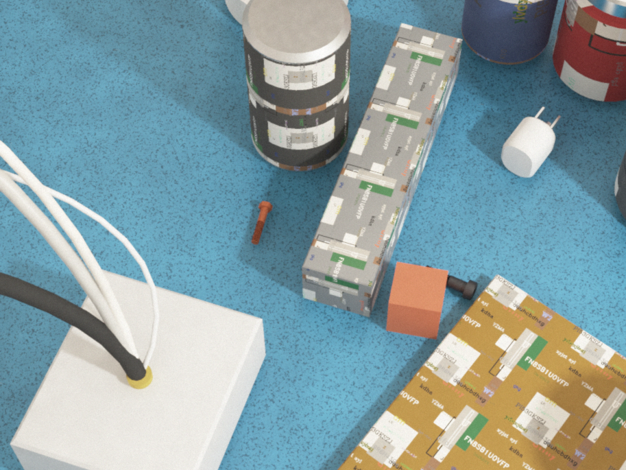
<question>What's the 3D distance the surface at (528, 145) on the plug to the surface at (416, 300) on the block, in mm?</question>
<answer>142 mm</answer>
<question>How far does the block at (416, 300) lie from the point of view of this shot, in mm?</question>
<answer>750 mm</answer>
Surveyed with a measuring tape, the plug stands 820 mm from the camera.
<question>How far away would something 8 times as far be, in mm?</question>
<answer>6560 mm</answer>
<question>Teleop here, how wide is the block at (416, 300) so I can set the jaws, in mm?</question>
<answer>31 mm</answer>
